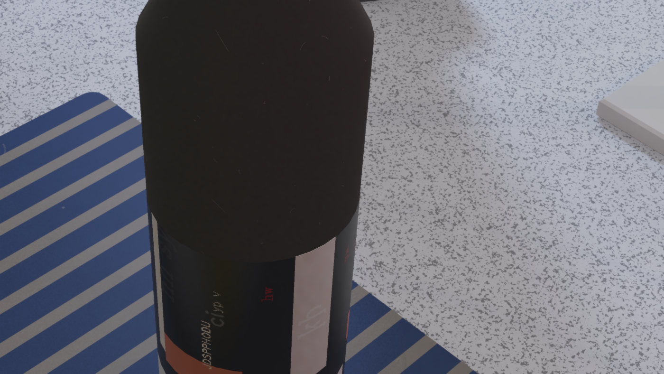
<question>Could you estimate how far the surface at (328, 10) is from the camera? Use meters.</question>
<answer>0.417 m</answer>
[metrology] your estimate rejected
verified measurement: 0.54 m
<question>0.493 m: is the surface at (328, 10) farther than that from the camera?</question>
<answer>Yep</answer>
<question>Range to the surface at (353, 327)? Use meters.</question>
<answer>0.839 m</answer>
